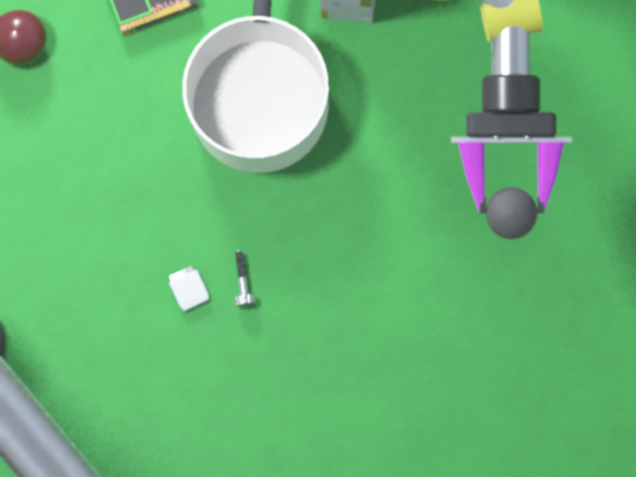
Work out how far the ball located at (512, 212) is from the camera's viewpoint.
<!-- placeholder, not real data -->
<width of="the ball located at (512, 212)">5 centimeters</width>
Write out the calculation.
Actual span ≈ 5.5 cm
Endpoints: (485, 213), (536, 213)
Span in pixels = 536 − 485 = 51 px
Focal length ≈ 2850 px
Distance = focal length × actual span / span in pixels = 2850 × 5.5 / 51 = 307.4 cm
